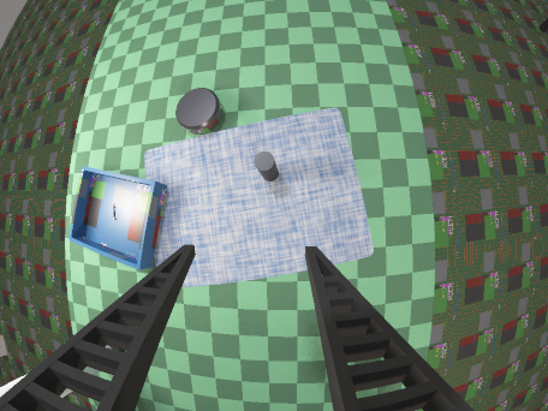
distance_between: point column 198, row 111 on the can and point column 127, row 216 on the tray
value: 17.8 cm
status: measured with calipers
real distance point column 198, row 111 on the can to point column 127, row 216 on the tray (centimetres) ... 17.8
